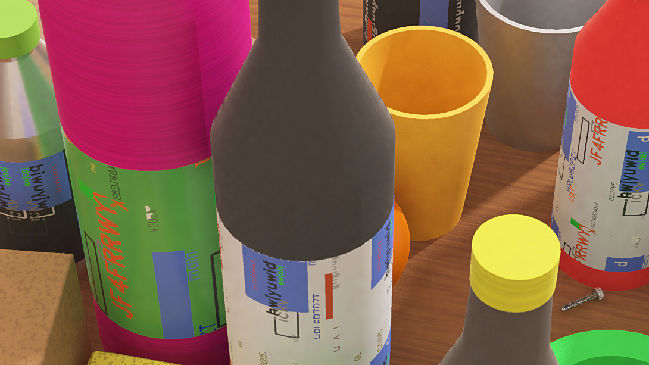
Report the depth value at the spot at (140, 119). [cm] 64.5 centimeters from the camera.
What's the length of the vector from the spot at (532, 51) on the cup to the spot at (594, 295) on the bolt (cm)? Around 13.2 centimeters, point to point.
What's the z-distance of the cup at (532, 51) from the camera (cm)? 82.6 centimeters from the camera.
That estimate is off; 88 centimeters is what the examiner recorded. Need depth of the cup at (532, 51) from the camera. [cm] 88 centimeters from the camera.
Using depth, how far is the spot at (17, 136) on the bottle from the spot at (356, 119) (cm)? Straight line: 22.4 centimeters.
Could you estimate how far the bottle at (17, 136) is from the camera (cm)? The depth is 79.3 centimeters.
